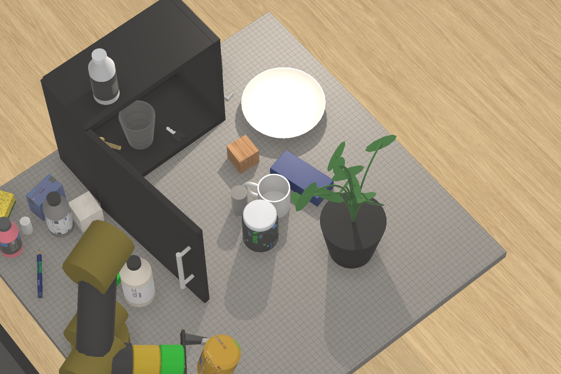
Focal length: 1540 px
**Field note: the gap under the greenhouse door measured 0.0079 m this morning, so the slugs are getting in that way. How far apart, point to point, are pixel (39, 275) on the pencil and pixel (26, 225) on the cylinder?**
0.11 m

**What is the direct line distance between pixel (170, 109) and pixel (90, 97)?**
0.37 m

